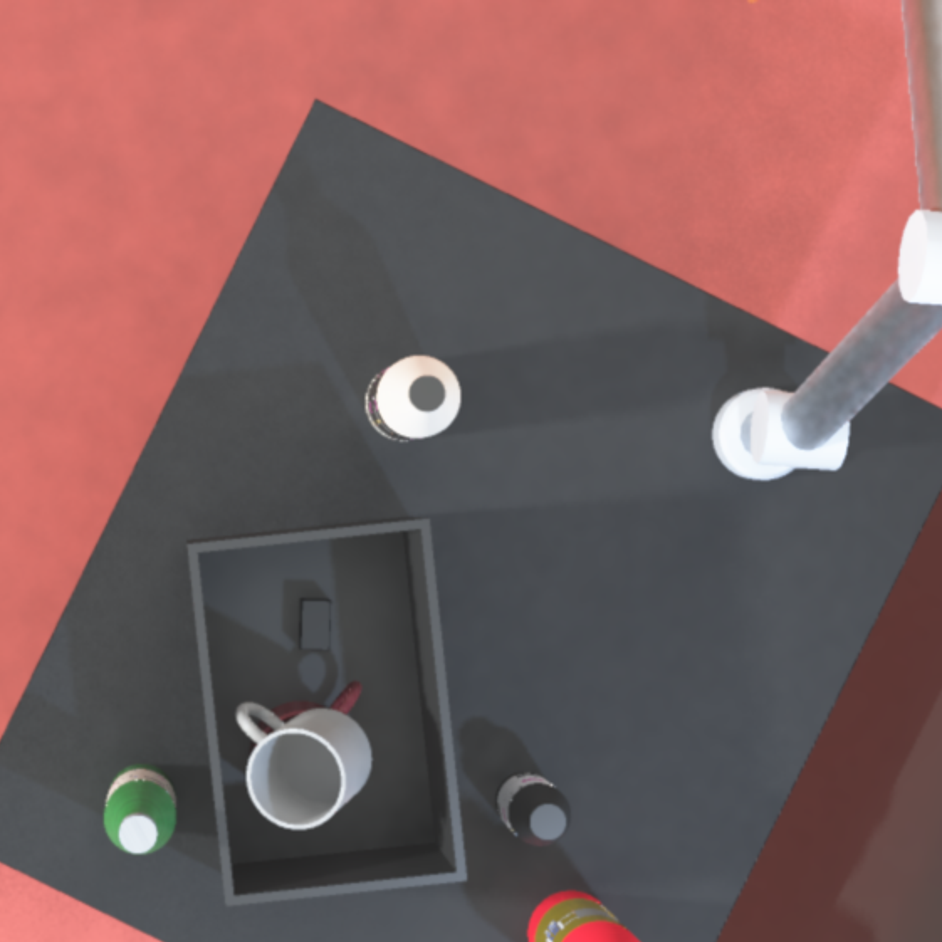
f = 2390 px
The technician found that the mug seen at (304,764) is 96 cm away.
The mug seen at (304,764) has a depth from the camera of 96 cm.
